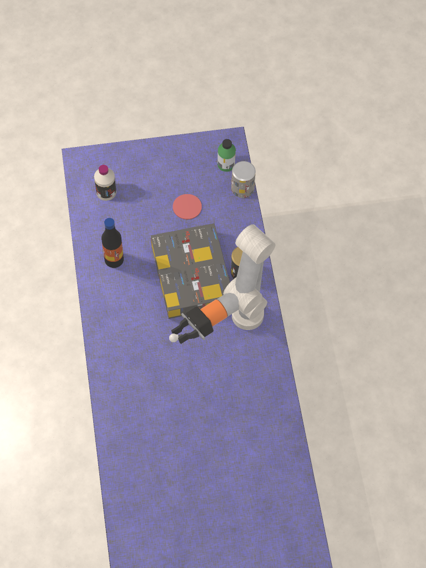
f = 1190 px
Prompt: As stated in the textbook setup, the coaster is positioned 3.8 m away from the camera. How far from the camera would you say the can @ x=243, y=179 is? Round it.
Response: 3.7 m

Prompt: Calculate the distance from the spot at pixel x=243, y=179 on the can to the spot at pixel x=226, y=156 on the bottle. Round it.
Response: 0.1 m

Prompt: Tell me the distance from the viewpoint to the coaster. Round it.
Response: 3.8 m

